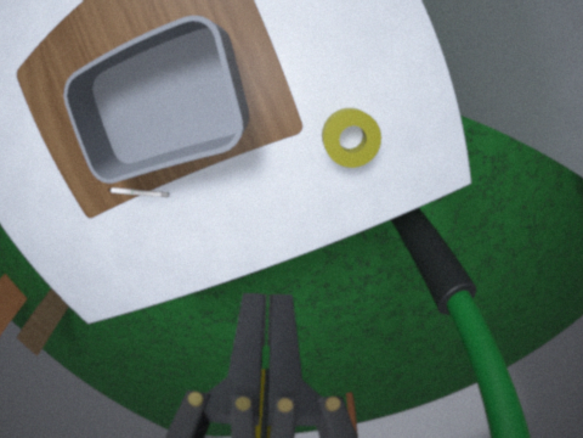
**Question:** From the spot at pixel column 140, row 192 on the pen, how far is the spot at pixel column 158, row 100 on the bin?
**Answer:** Approximately 13.2 cm

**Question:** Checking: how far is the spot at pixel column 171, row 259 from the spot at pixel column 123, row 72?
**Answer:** Approximately 29.1 cm

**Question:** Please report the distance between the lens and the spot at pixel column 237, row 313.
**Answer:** Approximately 173.8 cm

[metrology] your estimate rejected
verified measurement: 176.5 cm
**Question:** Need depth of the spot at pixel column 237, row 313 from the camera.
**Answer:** 176.5 cm

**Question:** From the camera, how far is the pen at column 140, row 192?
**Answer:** Approximately 33.9 cm

